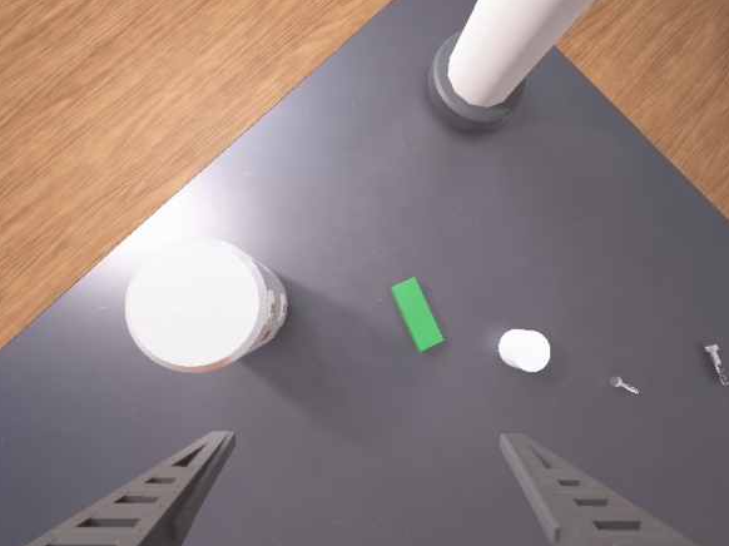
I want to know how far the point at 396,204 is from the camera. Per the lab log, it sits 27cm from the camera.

27cm.

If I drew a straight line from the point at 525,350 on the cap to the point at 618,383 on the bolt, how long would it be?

8.7cm.

